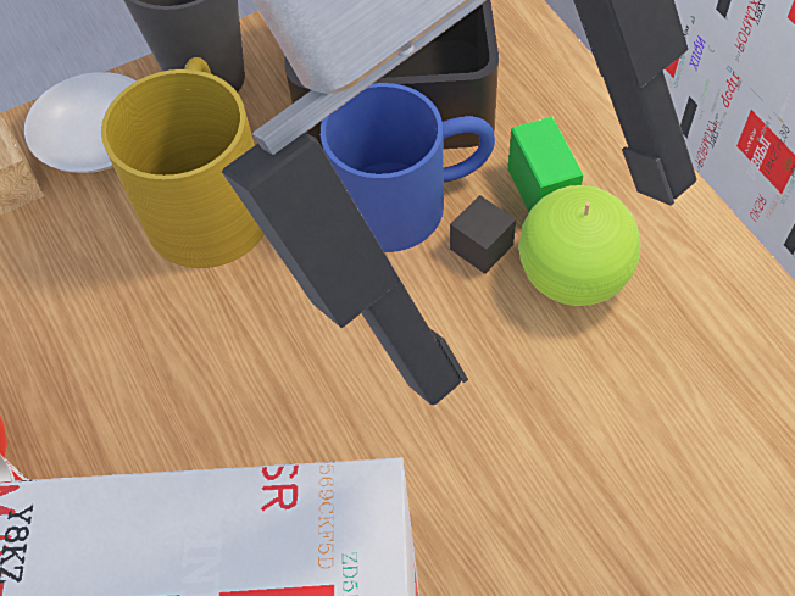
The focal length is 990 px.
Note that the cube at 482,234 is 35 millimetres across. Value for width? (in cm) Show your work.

True span = 3.5 cm (given)
There's nothing to calculate: the width is 3.5 cm.
